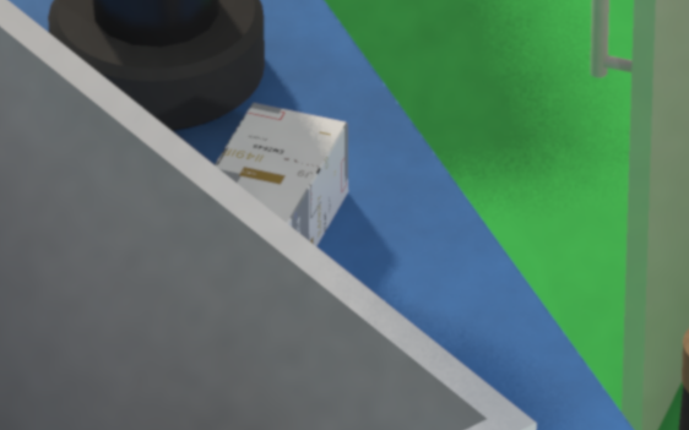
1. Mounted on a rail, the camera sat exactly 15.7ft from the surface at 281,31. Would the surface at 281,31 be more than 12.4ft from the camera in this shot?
Yep.
